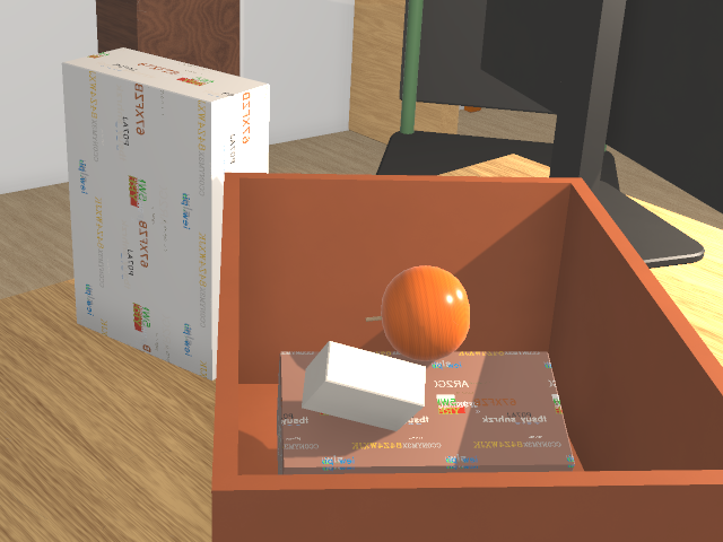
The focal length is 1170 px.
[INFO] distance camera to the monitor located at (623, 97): 44 inches
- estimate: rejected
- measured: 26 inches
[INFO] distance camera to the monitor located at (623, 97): 26 inches
